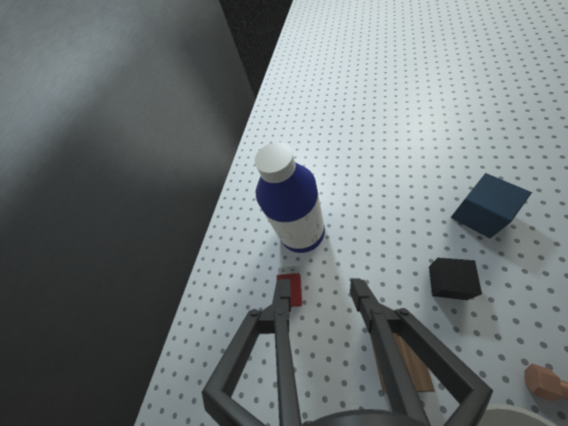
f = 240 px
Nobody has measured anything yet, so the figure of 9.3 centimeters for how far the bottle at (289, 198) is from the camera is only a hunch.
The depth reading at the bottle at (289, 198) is 19.7 centimeters.
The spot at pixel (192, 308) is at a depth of 28.2 centimeters.
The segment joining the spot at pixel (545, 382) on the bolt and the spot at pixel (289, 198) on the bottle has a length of 23 centimeters.
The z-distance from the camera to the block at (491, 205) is 22.3 centimeters.
